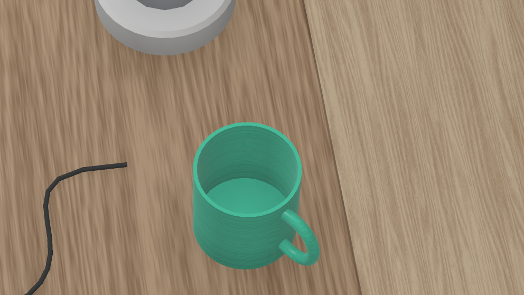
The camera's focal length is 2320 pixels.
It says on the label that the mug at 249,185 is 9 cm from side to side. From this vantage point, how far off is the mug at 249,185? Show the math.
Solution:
Actual span = 9.0 cm (given)
Edge pixels: (192, 199), (299, 192)
Span in pixels = sqrt((299 - 192)**2 + (199 - 192)**2) = 107 px
Depth = focal length * actual span / span in pixels = 2320 * 9.0 / 107 = 195.1 cm
